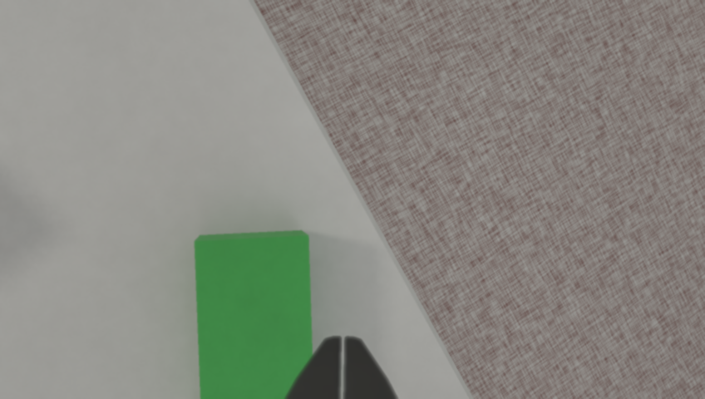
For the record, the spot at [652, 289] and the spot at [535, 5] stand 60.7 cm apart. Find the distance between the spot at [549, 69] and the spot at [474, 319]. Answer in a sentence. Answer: It comes to 48.8 cm.
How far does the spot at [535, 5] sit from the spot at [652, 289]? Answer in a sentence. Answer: It's 60.7 cm, as stated.
